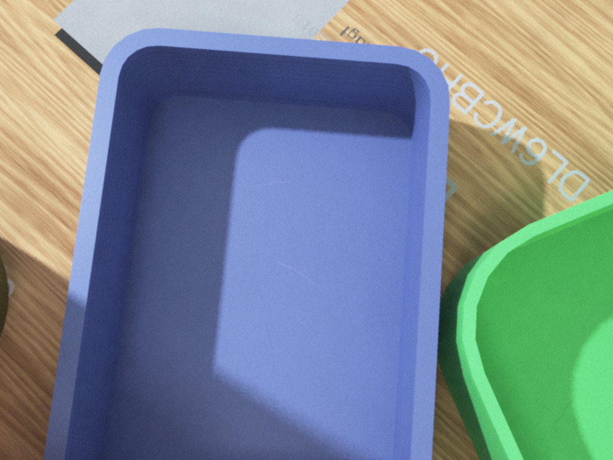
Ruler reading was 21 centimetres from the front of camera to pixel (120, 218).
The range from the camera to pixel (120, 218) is 21 centimetres.
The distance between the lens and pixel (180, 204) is 23 centimetres.
